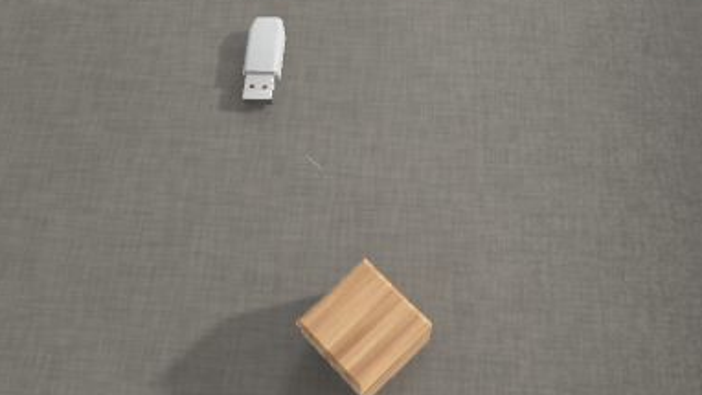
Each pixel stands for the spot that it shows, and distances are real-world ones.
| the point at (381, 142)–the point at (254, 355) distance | 97mm |
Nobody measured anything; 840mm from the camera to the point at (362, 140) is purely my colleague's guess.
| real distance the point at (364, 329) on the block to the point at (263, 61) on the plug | 127mm |
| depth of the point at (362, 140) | 251mm |
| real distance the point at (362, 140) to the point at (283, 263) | 60mm |
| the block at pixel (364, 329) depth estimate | 188mm |
